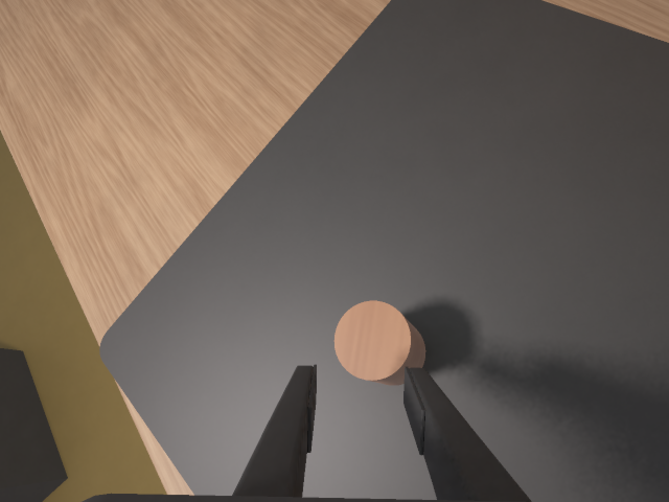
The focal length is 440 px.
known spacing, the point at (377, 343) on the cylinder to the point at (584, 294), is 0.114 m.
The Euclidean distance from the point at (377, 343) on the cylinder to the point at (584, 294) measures 0.114 m.
